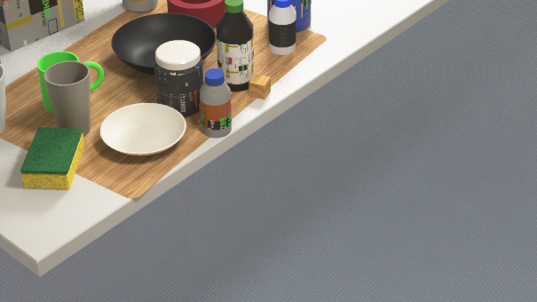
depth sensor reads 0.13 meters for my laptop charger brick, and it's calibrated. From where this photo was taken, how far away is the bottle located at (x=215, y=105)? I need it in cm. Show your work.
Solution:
Actual span: about 11.0 cm
Edge pixels: (214, 68), (216, 137)
Apparent span = sqrt((216 - 214)^2 + (137 - 68)^2) = 69 px
Focal length: about 1000 px
Distance from the camera = focal length * actual span / apparent span = 1000 * 11.0 / 69 = 159.4 cm
